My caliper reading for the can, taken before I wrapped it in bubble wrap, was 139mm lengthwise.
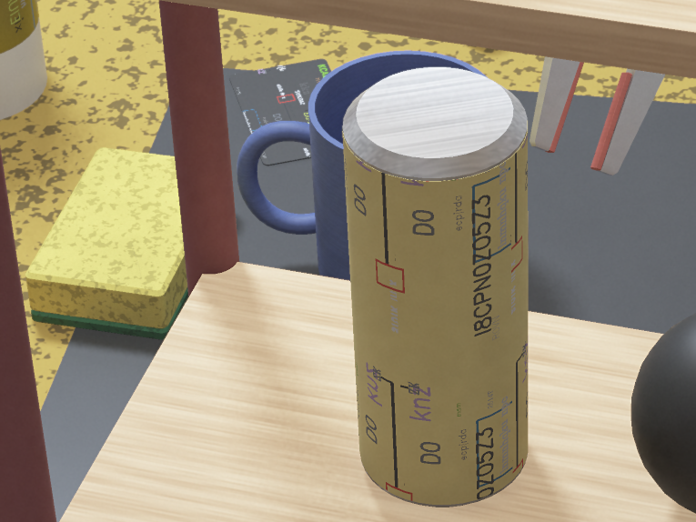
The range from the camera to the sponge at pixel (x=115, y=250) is 1282mm.
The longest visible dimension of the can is 139mm.
